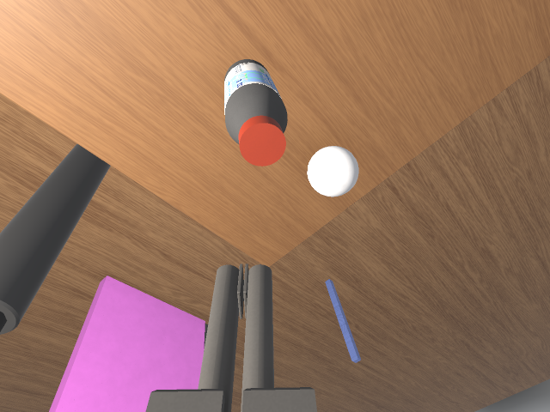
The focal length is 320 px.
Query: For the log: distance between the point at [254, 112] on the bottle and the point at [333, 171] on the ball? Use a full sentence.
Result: The Euclidean distance from the point at [254, 112] on the bottle to the point at [333, 171] on the ball measures 5.6 inches.
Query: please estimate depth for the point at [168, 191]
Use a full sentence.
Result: The distance between the lens and the point at [168, 191] is 14.9 inches.
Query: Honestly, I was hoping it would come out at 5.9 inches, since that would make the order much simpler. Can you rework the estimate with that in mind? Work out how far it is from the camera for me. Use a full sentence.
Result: The range from the camera to the point at [168, 191] is 14.9 inches.
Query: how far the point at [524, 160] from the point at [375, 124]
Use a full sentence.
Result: Taking depth into account, the point at [524, 160] and the point at [375, 124] are 66.2 inches apart.
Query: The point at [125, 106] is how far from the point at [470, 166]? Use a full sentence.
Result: The Euclidean distance from the point at [470, 166] to the point at [125, 106] measures 66 inches.
